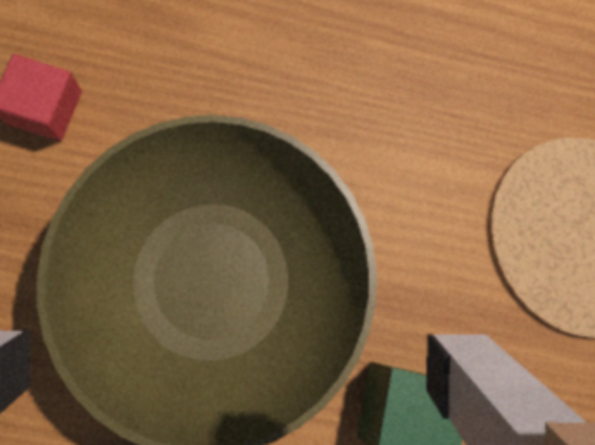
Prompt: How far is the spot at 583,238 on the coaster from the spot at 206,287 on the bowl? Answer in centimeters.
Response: 18.6 centimeters.

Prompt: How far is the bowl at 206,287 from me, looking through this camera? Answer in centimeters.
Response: 26.6 centimeters.

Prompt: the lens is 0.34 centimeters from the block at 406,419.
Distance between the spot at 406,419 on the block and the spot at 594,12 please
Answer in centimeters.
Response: 24.3 centimeters.

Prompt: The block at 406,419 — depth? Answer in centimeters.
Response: 0.34 centimeters can't be right. It looks like about 24.2 centimeters.

